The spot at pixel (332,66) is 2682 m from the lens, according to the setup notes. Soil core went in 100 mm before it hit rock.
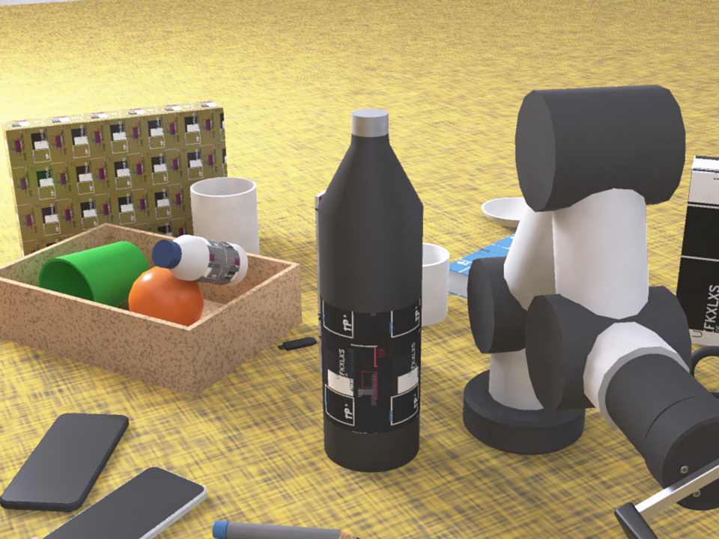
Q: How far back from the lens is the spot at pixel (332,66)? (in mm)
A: Roughly 2682 mm. The 2682 m figure must have the wrong number or unit.
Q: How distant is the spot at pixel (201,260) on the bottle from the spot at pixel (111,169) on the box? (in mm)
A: 341 mm
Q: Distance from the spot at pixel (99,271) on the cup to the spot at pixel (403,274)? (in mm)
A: 449 mm
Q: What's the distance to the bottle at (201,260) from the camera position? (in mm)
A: 1022 mm
